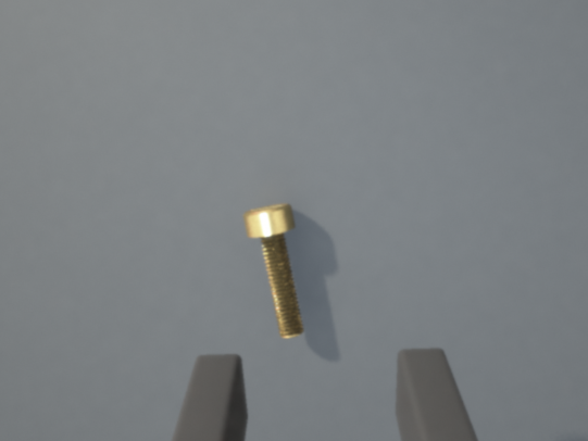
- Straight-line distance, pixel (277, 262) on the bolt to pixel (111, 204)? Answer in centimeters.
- 5 centimetres.
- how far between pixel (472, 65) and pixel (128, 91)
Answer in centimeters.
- 8.3 centimetres.
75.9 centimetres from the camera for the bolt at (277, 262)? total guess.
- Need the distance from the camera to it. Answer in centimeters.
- 11.8 centimetres.
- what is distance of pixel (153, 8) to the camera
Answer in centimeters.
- 12.4 centimetres.
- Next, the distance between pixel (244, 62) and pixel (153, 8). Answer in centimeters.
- 2.7 centimetres.
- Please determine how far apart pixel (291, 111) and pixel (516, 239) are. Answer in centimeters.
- 5.8 centimetres.
